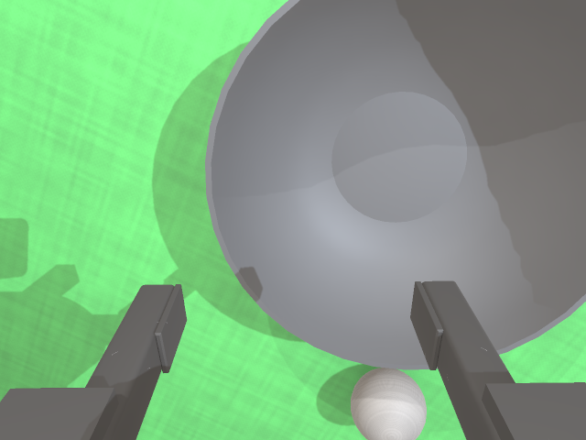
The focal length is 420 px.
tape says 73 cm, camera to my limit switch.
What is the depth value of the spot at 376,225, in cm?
approx. 27.3 cm
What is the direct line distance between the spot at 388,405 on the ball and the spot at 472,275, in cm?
approx. 10 cm
